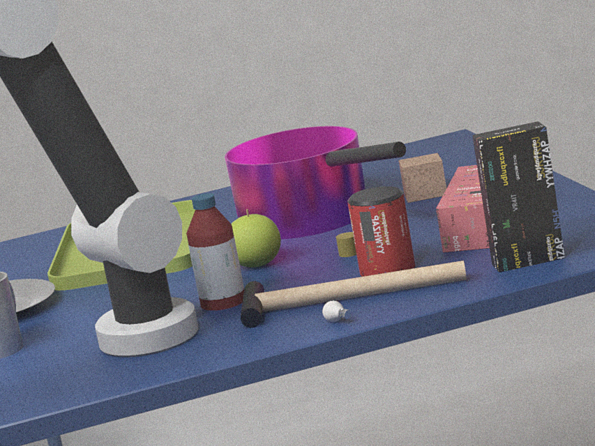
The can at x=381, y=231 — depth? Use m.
2.45 m.

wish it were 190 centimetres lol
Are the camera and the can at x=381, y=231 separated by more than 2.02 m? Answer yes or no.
Yes.

